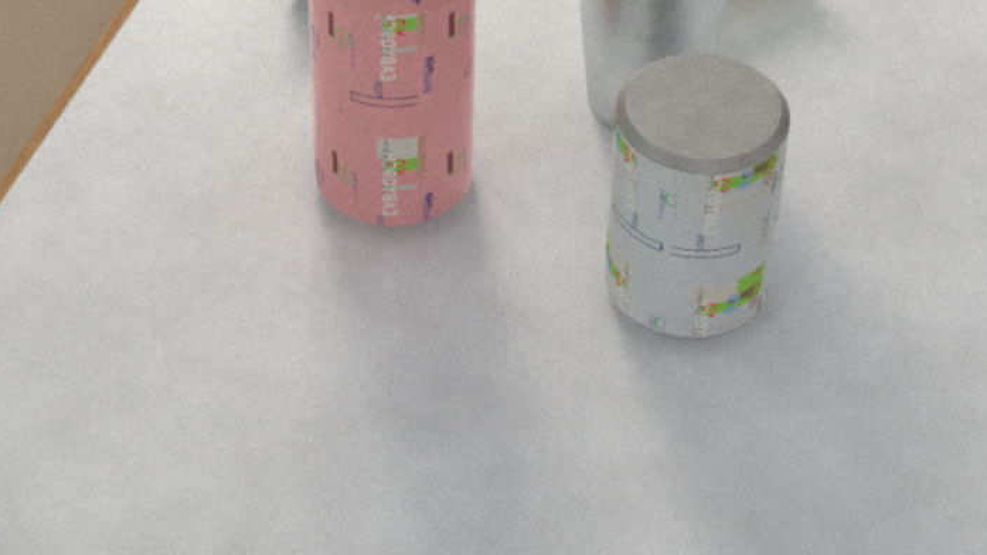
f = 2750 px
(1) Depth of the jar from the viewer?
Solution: Roughly 119 centimeters from the viewpoint.
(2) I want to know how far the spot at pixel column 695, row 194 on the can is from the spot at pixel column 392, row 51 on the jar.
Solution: Roughly 14 centimeters in a straight line.
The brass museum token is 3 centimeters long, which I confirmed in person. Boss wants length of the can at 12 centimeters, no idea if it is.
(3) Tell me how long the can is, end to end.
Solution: That's around 13 centimeters.
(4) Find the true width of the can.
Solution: Looks like 7 centimeters.
